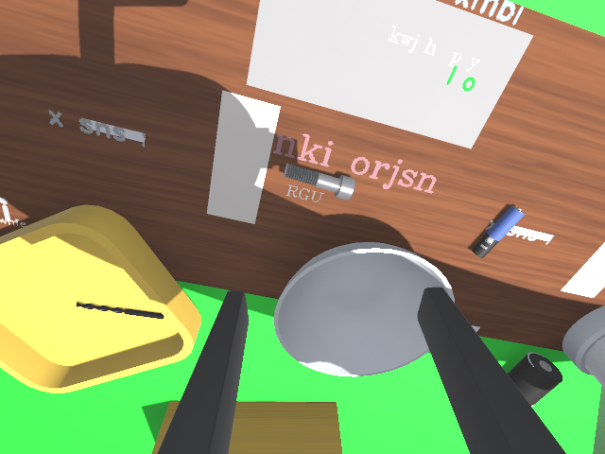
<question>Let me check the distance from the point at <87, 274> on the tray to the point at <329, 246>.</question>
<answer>Estimated: 7.8 in.</answer>
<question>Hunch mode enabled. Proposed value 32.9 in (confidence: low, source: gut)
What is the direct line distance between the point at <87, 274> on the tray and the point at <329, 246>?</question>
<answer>That's roughly 7.8 in.</answer>
